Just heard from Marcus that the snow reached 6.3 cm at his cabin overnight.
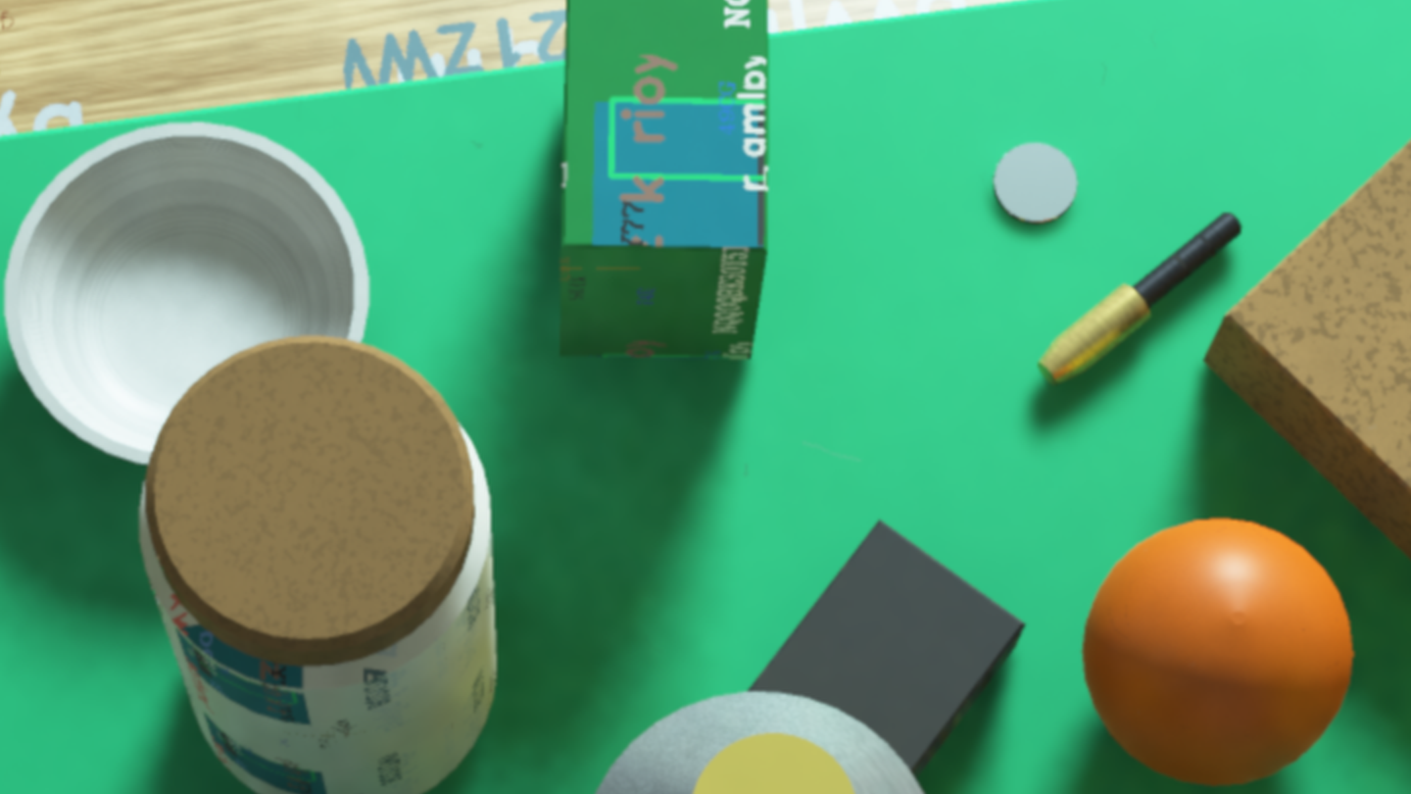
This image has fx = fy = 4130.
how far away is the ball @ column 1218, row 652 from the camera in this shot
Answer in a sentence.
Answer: The camera is 85.2 cm from the ball @ column 1218, row 652.
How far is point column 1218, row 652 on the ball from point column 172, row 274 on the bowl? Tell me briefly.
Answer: Straight line: 24.9 cm.
